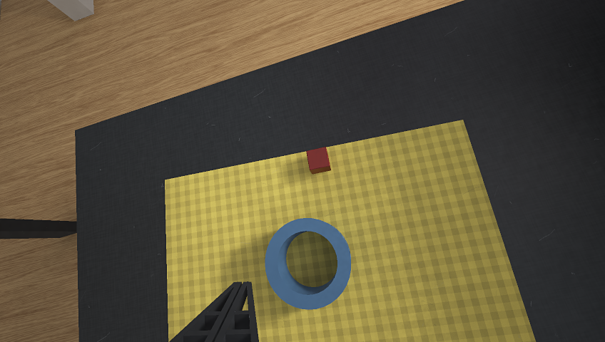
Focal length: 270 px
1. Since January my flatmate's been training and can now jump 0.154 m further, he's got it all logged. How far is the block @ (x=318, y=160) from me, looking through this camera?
0.38 m
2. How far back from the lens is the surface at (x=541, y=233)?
0.339 m
